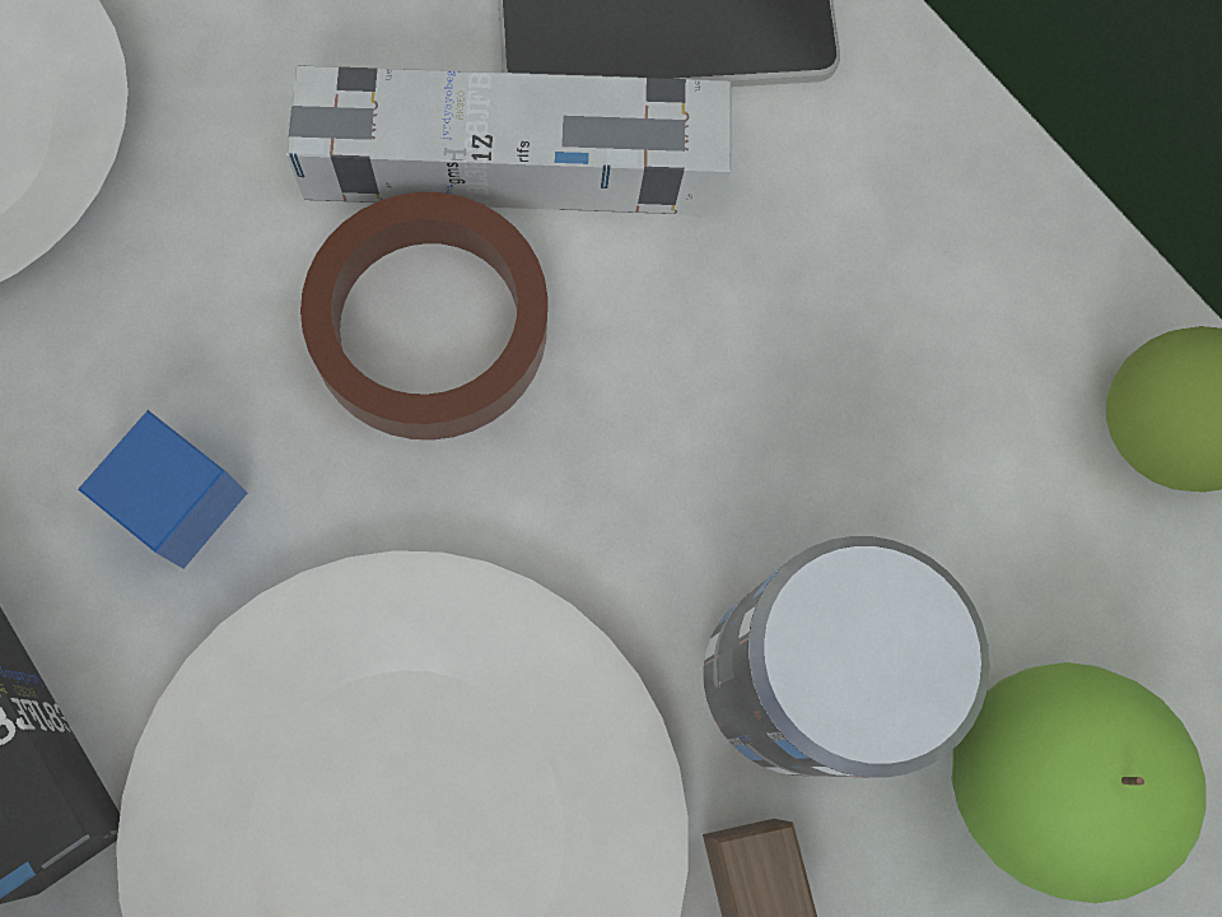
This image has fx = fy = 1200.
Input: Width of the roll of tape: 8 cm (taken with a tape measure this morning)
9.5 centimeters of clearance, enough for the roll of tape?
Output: yes
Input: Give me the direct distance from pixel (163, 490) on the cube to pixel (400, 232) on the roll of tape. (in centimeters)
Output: I get 11.7 centimeters.
